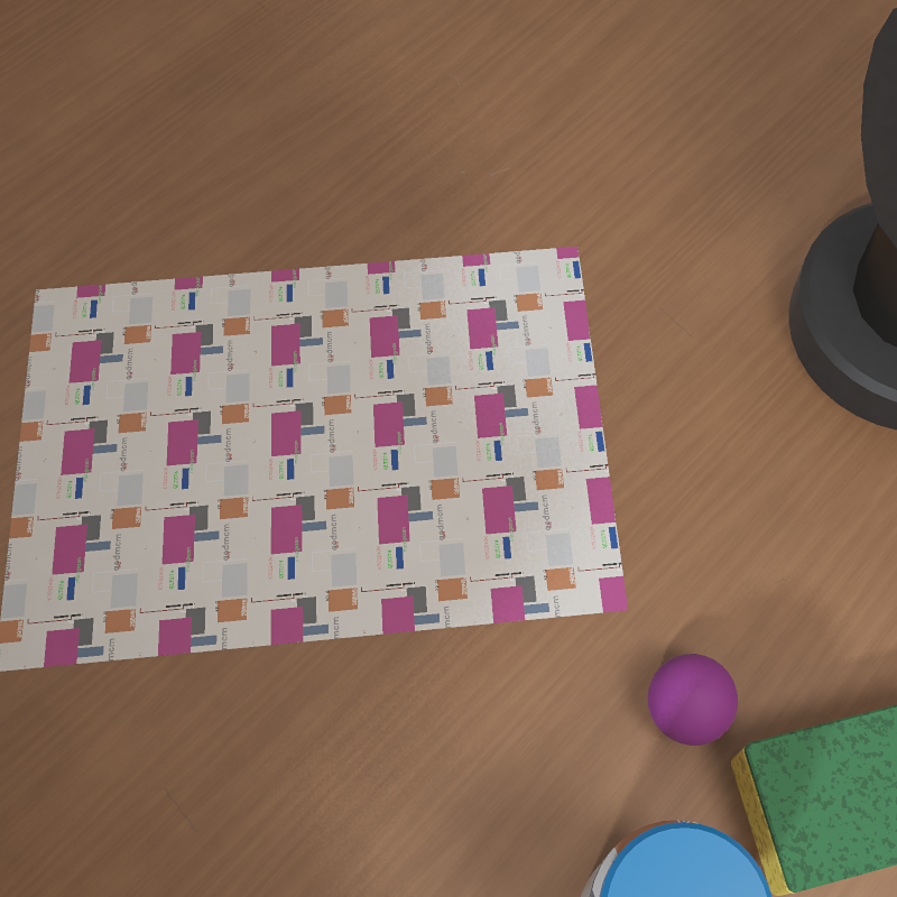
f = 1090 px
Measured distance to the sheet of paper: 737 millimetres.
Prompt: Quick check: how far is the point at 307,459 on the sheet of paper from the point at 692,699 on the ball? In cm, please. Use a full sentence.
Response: The 3D distance between the point at 307,459 on the sheet of paper and the point at 692,699 on the ball comes to 30.4 cm.

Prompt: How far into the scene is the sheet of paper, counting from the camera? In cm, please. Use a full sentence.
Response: Along the camera's viewing axis, the sheet of paper is 73.7 cm out.

